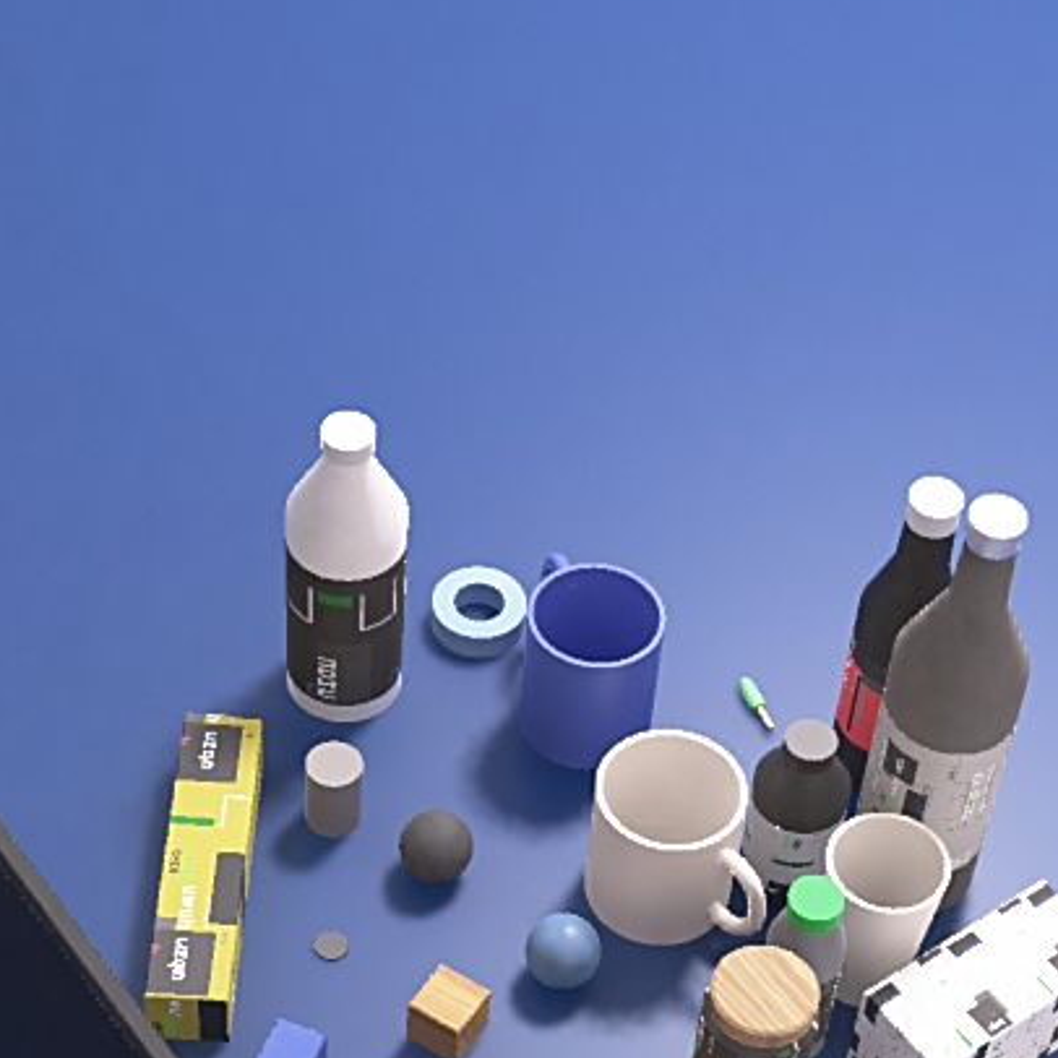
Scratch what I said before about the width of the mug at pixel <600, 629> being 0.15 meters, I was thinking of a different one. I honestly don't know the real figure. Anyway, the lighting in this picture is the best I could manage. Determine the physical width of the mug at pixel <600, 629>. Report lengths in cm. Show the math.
Distance from the camera ≈ 179.9 cm
Edges: (524, 655), (658, 673)
Size in the image = √((658 − 524)² + (673 − 655)²) = 135 px
Focal length ≈ 3090 px
Actual size = distance from the camera × size in the image / focal length = 179.9 × 135 / 3090 = 7.9 cm
